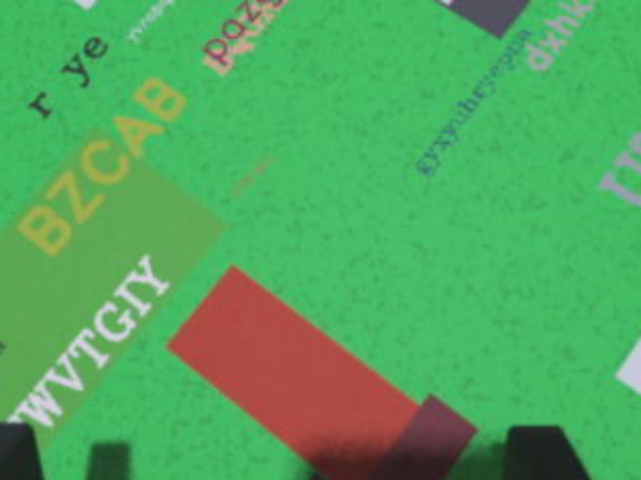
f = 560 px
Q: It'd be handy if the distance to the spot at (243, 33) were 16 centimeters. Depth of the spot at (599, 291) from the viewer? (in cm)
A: 12.5 centimeters
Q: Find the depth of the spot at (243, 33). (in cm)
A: 15.8 centimeters
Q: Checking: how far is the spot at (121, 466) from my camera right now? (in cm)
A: 13 centimeters
